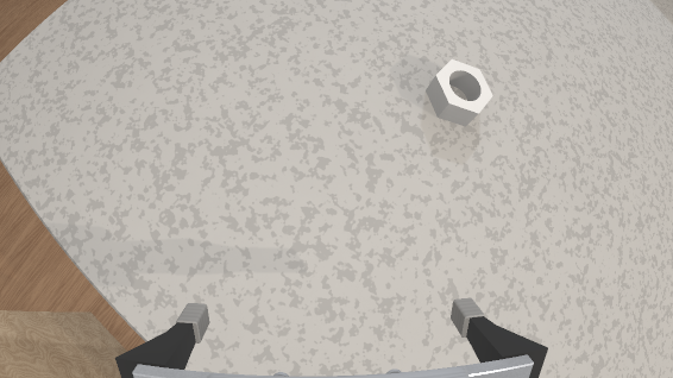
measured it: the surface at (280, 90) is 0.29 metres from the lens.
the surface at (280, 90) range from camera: 0.29 metres
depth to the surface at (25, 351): 0.46 metres
